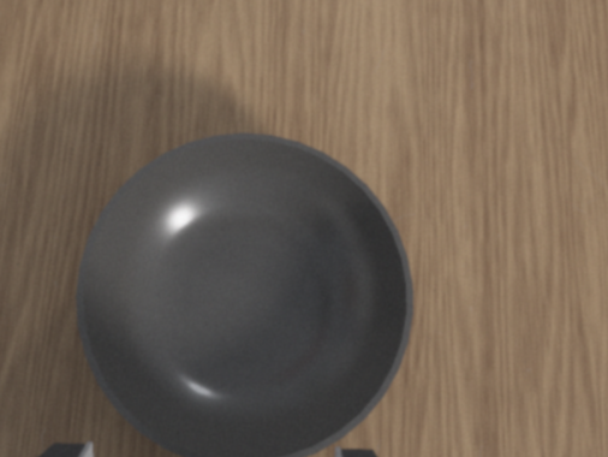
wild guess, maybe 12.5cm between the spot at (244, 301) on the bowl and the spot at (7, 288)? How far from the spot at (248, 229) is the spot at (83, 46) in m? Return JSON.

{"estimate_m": 0.127}

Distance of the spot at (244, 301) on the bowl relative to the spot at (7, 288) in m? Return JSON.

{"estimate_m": 0.108}

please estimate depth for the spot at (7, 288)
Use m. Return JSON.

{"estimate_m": 0.321}

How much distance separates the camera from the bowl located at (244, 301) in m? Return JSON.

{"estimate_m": 0.33}

